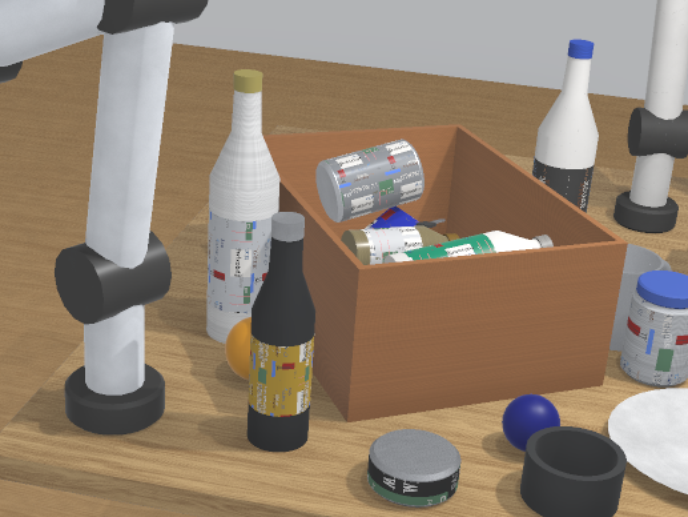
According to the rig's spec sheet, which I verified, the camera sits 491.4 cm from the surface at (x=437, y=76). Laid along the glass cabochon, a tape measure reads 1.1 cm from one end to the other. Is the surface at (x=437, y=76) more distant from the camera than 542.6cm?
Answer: no
